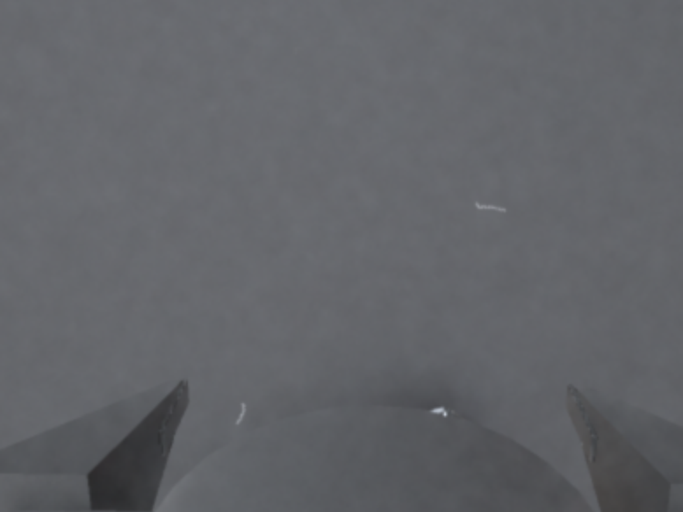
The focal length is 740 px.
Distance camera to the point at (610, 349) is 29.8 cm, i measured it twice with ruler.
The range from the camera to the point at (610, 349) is 29.8 cm.
